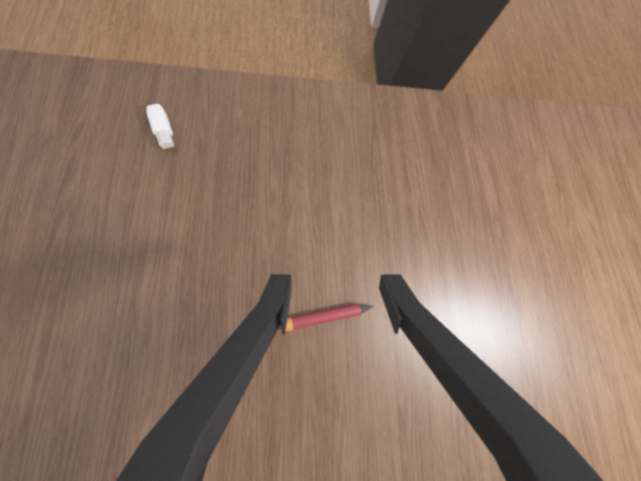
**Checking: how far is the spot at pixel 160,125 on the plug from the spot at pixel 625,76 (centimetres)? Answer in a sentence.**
The 3D distance between the spot at pixel 160,125 on the plug and the spot at pixel 625,76 comes to 279.5 centimetres.

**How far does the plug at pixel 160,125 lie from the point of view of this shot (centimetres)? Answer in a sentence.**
The plug at pixel 160,125 has a depth from the camera of 23.7 centimetres.

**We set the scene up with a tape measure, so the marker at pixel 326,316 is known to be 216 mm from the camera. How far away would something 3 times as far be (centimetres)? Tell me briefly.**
Going by the figure you gave, it's 64.8 centimetres.

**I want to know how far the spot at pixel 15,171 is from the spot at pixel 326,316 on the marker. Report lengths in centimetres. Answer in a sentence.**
Going straight from the spot at pixel 326,316 on the marker to the spot at pixel 15,171 covers 32.9 centimetres.

